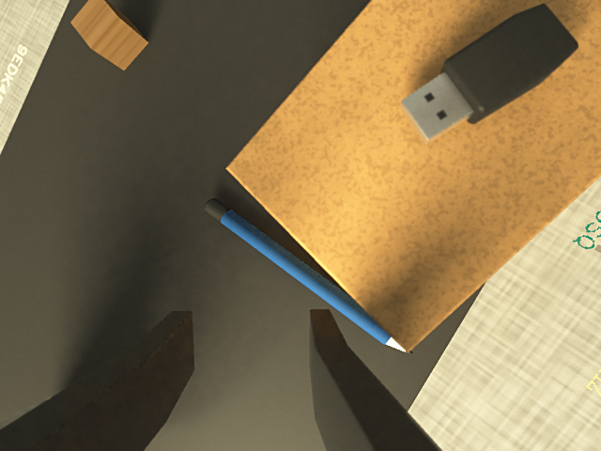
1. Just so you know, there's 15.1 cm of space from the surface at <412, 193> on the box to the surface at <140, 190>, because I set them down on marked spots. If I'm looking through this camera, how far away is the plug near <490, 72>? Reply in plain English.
The plug near <490, 72> has a depth from the camera of 5.6 cm.
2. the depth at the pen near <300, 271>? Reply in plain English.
The depth of the pen near <300, 271> is 13.6 cm.
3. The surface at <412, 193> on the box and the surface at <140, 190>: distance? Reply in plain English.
The straight-line distance between the surface at <412, 193> on the box and the surface at <140, 190> is 15.1 cm.
